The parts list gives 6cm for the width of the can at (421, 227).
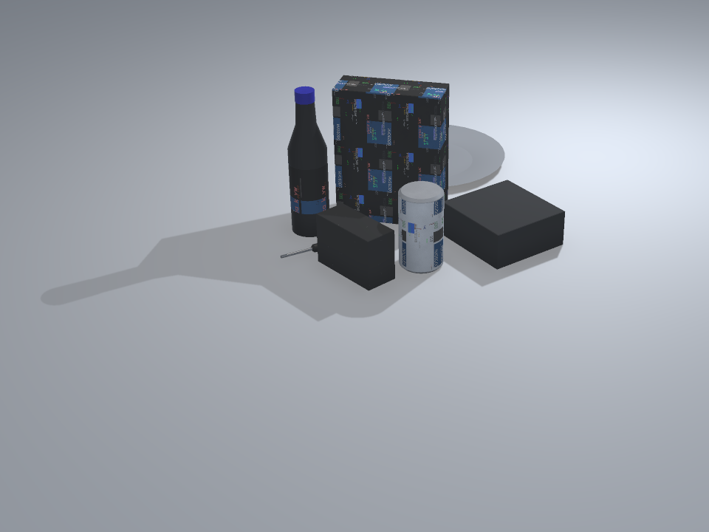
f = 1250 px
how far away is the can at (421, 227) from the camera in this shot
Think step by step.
Physical size: about 6.0 cm (your figure)
Edges: (398, 227), (443, 227)
Size in pixels = 443 - 398 = 45 px
Distance = focal length * physical size / size in pixels = 1250 * 6.0 / 45 = 166.7 cm
